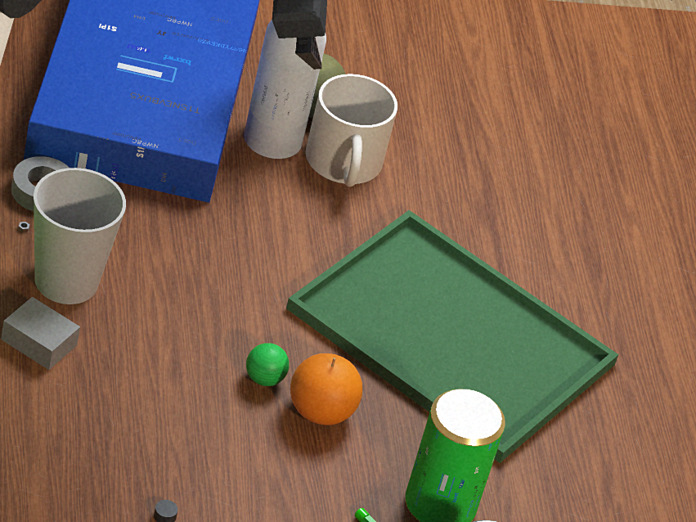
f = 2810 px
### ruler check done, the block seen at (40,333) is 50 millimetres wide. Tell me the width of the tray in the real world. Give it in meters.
0.21 metres

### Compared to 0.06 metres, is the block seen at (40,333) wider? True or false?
false

